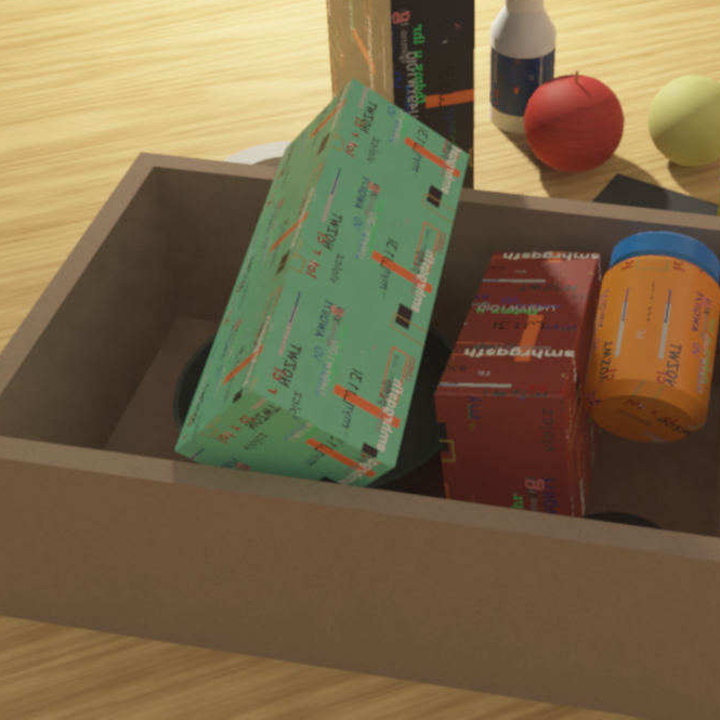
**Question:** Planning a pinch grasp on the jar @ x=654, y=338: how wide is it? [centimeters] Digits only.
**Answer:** 6.2

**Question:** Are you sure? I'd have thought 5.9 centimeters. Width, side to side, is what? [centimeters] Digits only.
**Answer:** 6.2

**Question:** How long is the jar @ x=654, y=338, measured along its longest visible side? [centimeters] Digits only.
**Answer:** 11

